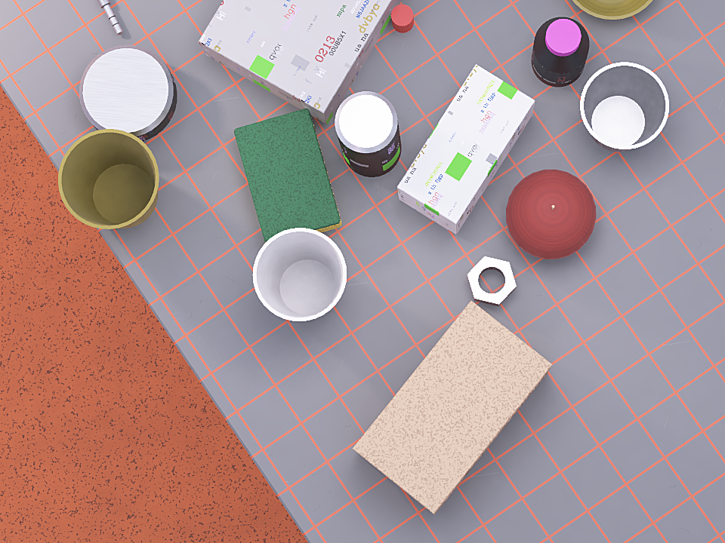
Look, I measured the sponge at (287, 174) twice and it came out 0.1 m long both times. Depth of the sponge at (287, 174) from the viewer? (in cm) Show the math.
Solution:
Physical size ≈ 10.0 cm (given)
Opposite edges: (271, 118), (301, 227)
Size in the image = sqrt((301 - 271)^2 + (227 - 118)^2) = 113 px
Focal length ≈ 2160 px
Distance from the camera = focal length * physical size / size in the image = 2160 * 10.0 / 113 = 191.2 cm
